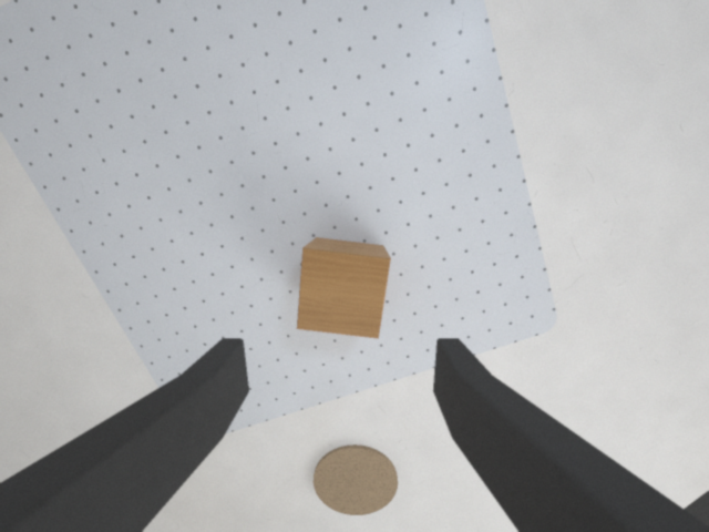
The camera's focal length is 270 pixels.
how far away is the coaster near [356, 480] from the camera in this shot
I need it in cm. 27.5 cm
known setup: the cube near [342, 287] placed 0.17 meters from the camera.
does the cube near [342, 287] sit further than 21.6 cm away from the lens nope
